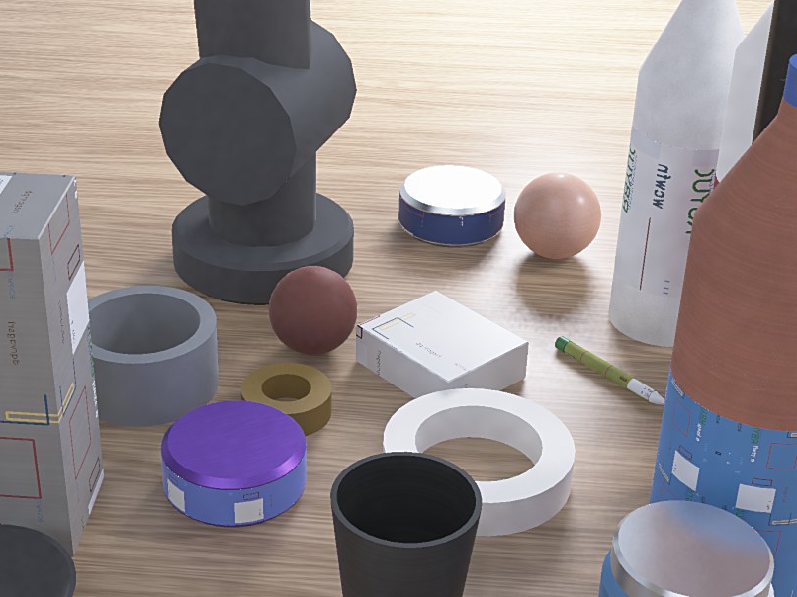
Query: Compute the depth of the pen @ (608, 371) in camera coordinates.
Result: 92.3 centimetres
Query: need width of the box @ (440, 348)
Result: 9.8 centimetres
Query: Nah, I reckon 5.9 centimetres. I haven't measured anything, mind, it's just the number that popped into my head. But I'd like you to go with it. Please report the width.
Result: 9.8 centimetres
